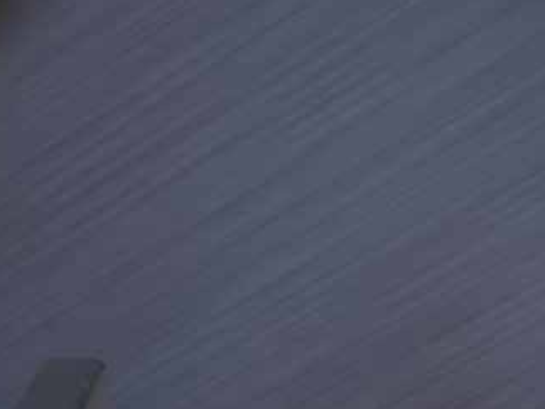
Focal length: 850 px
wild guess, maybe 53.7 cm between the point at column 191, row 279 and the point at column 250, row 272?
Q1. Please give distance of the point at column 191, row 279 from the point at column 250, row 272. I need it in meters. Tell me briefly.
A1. About 0.016 m apart.

